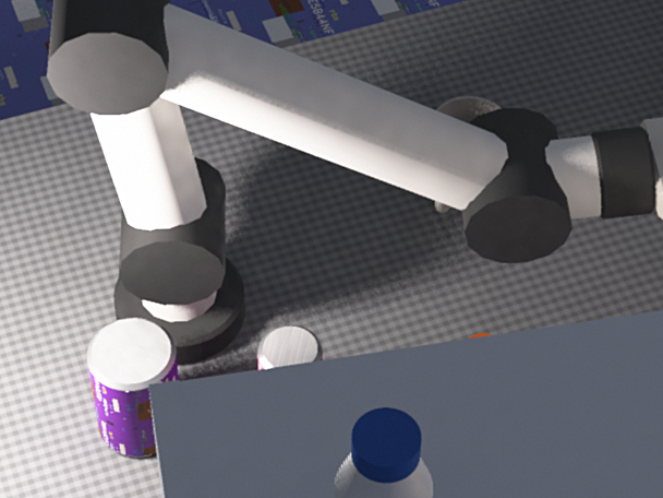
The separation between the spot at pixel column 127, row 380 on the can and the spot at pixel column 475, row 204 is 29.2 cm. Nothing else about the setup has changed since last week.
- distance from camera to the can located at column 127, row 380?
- 136.9 cm.
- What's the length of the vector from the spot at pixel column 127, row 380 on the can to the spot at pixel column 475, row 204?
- 29.2 cm
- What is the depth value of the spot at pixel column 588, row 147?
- 138.3 cm from the camera.
